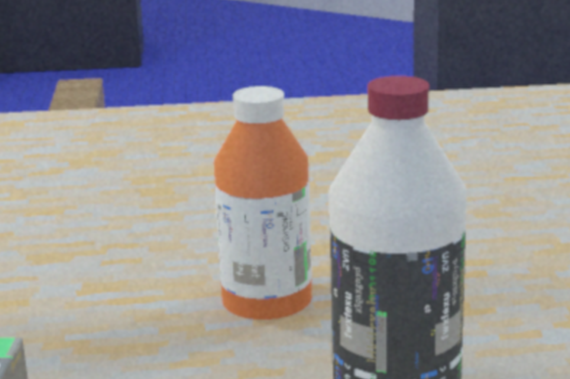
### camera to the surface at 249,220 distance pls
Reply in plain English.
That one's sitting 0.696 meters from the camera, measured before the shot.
I'll go with the given 0.696 meters.

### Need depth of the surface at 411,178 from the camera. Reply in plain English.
It's 0.549 meters away.

